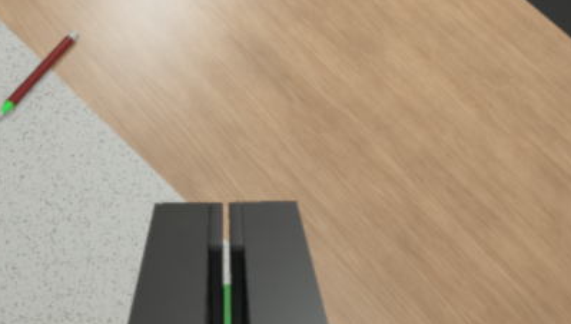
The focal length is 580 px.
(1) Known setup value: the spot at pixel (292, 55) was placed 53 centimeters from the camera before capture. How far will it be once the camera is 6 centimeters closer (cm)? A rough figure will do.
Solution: Going by the figure you gave, it's 47 centimeters.
